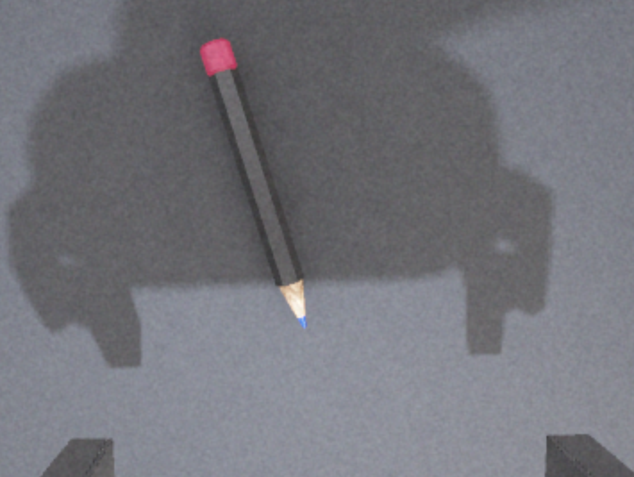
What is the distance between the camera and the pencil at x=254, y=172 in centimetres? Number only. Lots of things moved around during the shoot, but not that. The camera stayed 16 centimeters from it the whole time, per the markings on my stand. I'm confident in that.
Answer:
16
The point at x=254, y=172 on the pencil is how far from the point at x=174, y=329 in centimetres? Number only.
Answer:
5.7
